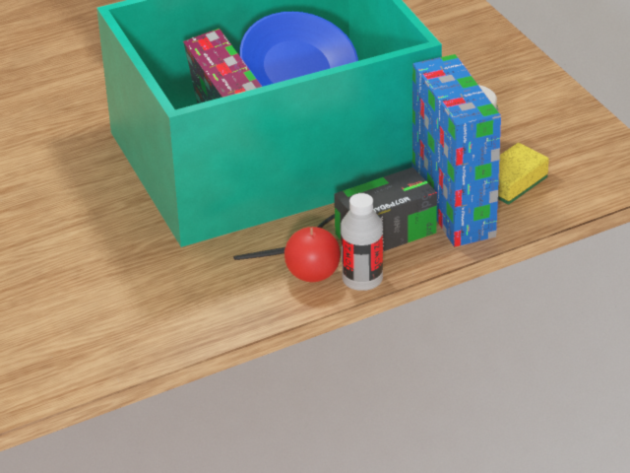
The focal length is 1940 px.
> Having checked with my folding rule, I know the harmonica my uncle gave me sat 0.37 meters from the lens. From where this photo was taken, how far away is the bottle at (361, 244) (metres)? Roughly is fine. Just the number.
2.6
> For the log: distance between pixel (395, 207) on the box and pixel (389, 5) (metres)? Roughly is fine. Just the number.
0.3
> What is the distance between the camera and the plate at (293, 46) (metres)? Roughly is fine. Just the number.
2.8
